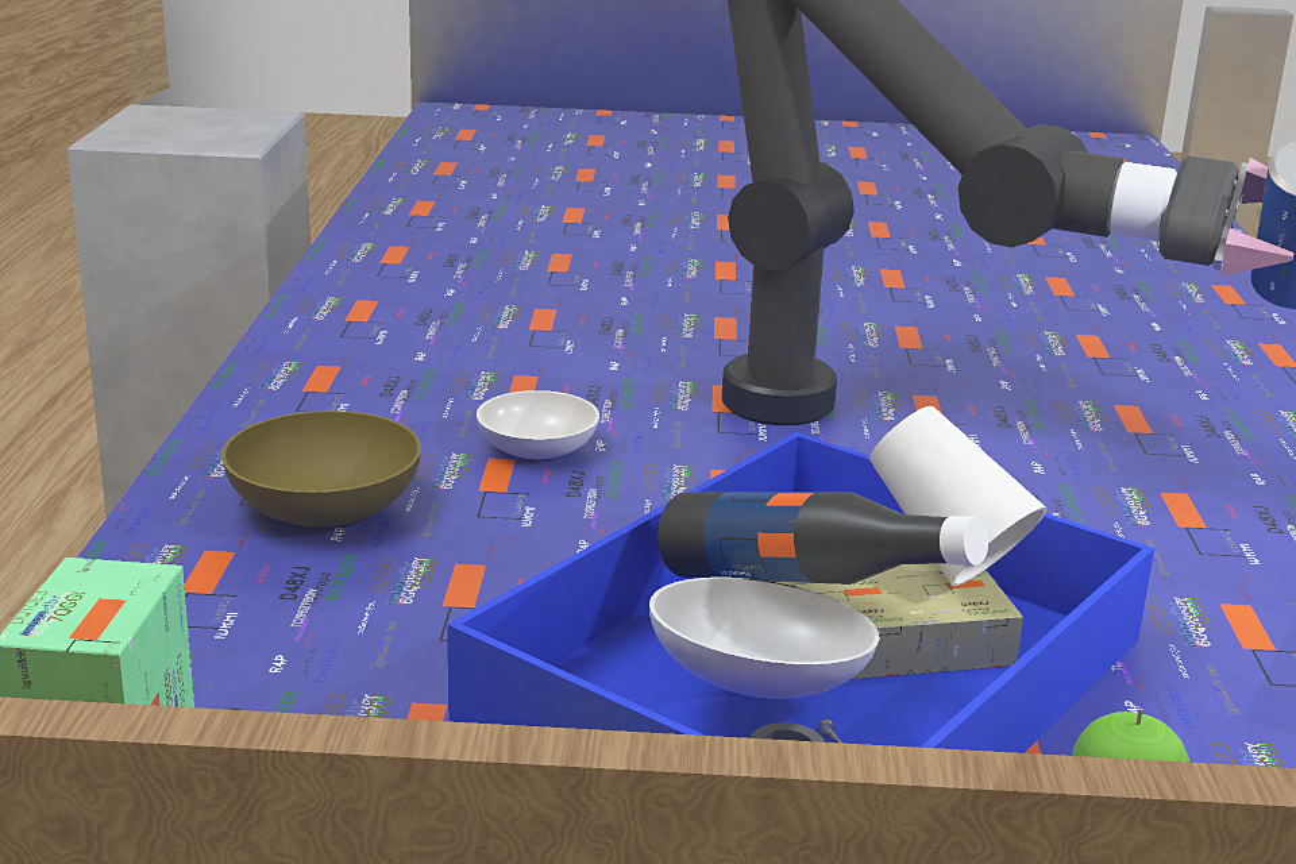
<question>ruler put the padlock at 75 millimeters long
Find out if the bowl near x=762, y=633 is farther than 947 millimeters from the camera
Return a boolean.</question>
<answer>True</answer>
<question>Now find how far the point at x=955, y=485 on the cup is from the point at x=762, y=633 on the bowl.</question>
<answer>Roughly 168 millimeters.</answer>
